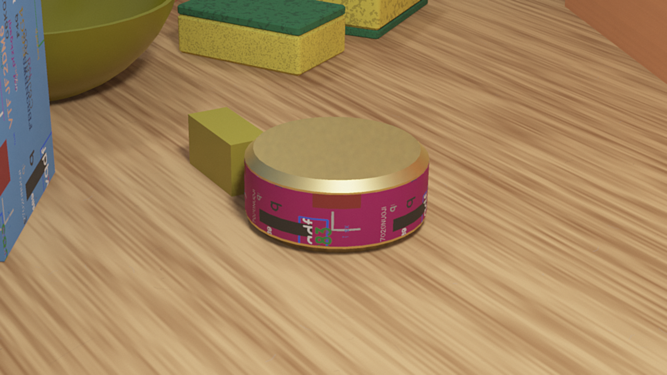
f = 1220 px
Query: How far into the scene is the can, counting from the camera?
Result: roughly 526 millimeters
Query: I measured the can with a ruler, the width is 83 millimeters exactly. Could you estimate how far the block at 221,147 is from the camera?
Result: roughly 593 millimeters
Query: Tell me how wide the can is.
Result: 83 millimeters
